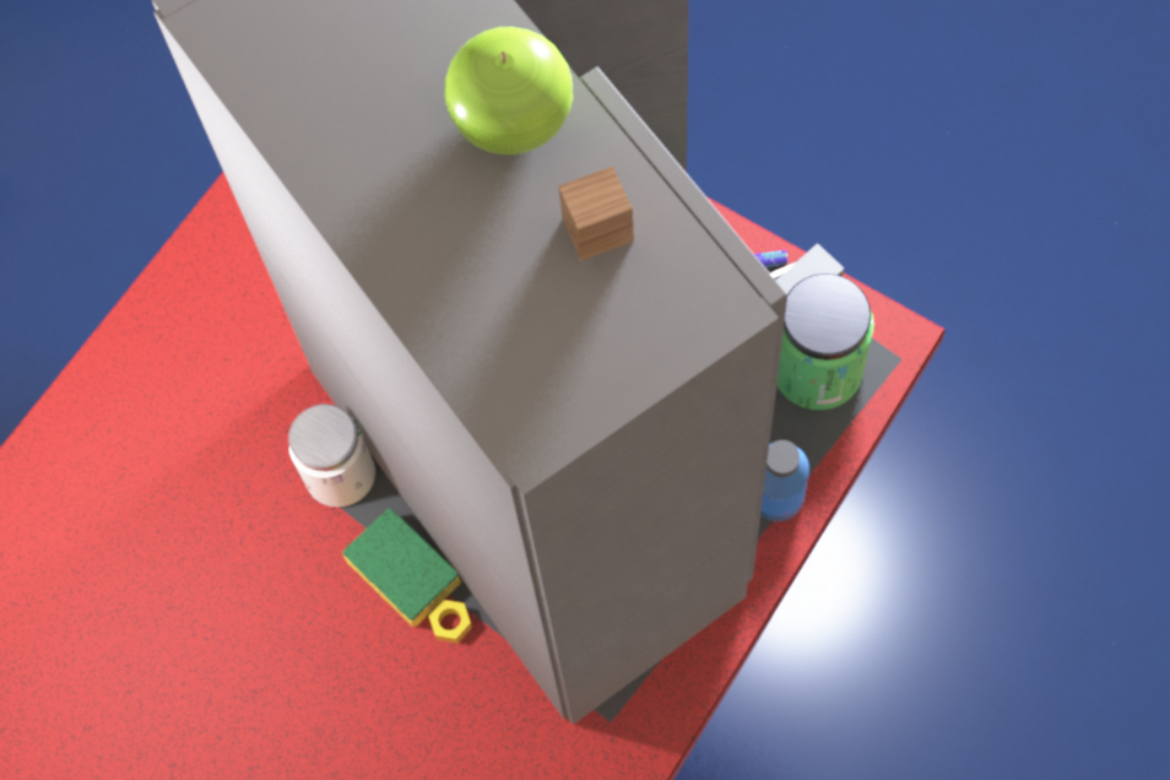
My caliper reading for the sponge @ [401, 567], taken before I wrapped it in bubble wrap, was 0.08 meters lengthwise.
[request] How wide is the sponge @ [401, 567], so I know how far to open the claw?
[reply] 0.05 meters
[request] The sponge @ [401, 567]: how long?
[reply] No need to estimate: it's 0.08 meters.
